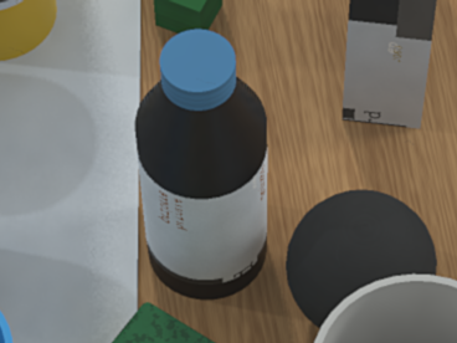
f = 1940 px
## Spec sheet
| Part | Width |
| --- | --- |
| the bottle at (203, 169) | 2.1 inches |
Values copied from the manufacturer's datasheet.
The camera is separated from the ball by 32.3 inches.
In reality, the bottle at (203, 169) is 2.1 inches wide.
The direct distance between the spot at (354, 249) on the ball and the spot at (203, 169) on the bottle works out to 3.1 inches.
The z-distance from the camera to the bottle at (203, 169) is 31 inches.
